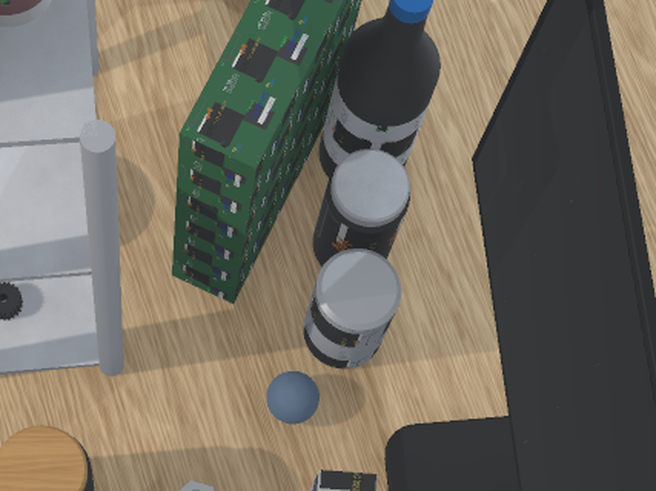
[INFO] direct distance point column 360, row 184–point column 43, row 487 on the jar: 0.328 m.
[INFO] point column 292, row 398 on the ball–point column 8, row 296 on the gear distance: 0.243 m.
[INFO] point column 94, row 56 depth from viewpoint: 1.474 m.
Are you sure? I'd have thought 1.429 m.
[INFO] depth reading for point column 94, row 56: 1.474 m.
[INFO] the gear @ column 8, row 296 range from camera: 1.414 m.
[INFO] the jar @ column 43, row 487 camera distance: 1.254 m.
